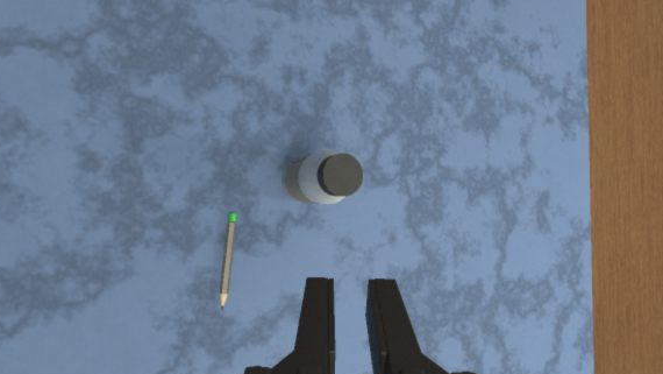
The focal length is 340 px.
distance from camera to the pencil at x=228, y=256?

11.8 inches

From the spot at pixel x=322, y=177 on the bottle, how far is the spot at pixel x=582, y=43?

18 inches

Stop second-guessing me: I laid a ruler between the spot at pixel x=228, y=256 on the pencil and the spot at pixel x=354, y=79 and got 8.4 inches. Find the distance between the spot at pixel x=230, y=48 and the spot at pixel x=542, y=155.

15.4 inches

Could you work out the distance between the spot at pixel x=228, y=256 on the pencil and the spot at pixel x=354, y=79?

8.4 inches

